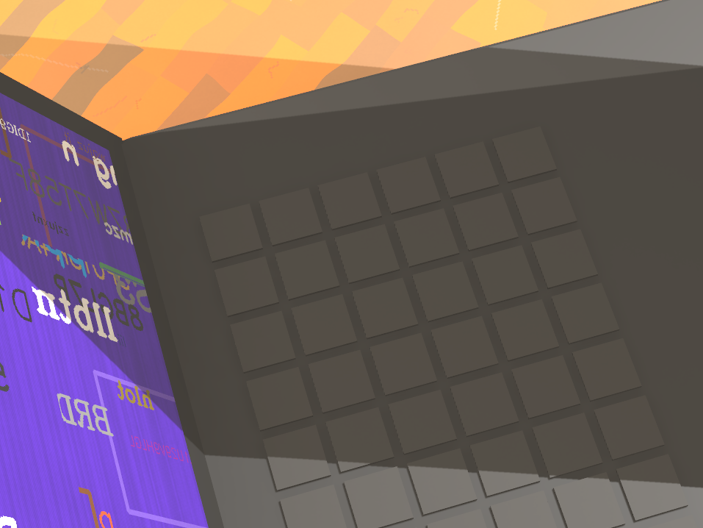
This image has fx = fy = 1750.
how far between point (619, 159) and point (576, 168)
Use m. 0.014 m or so.
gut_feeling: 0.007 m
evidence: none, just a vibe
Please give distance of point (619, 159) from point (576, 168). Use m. It's about 0.014 m.
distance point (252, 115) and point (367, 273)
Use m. It's about 0.067 m.
